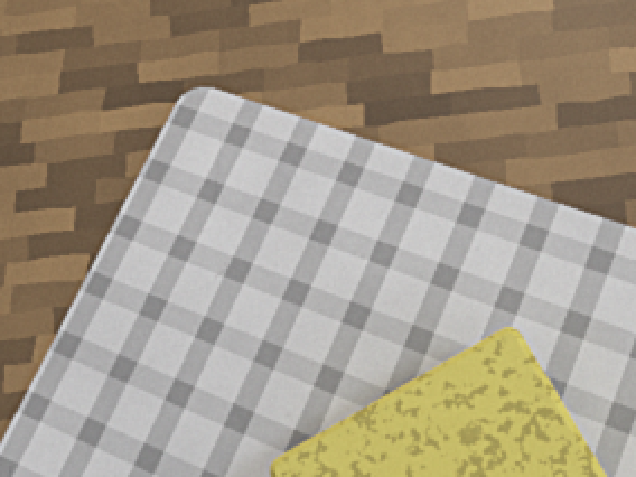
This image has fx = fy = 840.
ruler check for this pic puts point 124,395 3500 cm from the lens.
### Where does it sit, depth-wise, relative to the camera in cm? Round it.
About 27 cm, going by the photo. Is 3500 cm a typo?

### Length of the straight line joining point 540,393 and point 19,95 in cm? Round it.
22 cm

